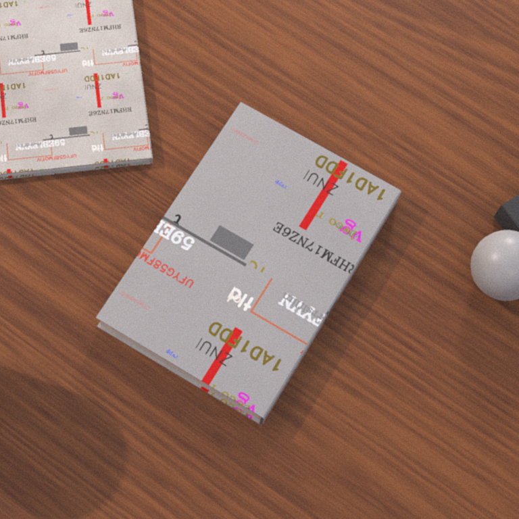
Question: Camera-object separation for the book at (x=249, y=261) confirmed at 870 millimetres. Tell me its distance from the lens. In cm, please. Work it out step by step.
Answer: Distance from the camera = 87.0 cm (as stated)
No estimate is needed, so the answer is 87.0 cm.
